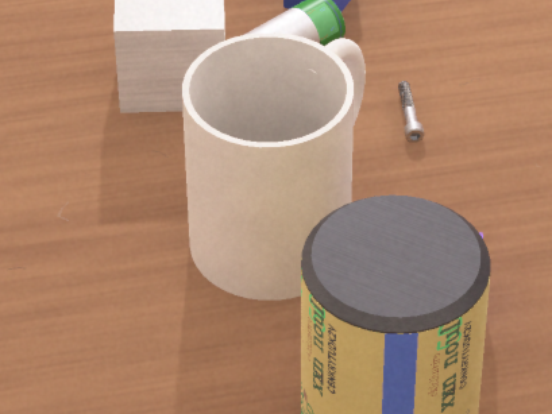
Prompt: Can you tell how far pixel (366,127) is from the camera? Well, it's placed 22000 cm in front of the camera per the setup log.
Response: That 22000 cm doesn't fit this picture. I'd estimate 107.5 cm.

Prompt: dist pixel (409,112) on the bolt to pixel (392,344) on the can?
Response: 24.9 cm

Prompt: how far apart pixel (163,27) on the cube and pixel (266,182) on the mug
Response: 13.8 cm

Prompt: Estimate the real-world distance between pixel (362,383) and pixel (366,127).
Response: 23.8 cm

